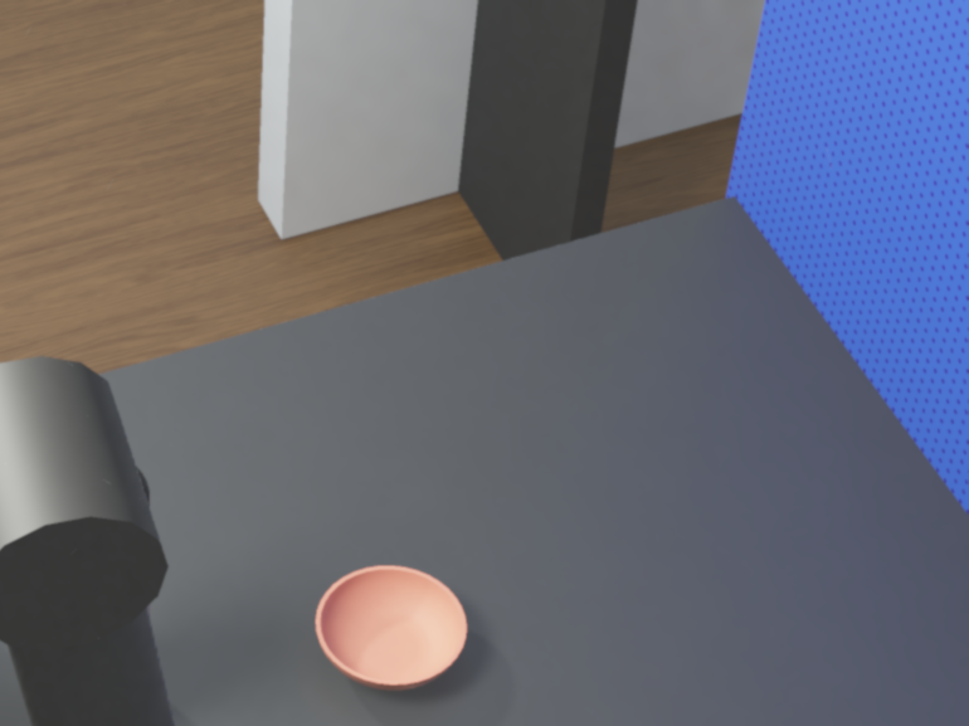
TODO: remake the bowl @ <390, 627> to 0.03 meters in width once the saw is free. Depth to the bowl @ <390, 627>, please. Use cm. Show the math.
Real span ≈ 10.8 cm
Edge pixels: (317, 628), (466, 628)
Span in pixels = 466 - 317 = 149 px
Focal length ≈ 2970 px
Depth = focal length * real span / span in pixels = 2970 * 10.8 / 149 = 215.3 cm
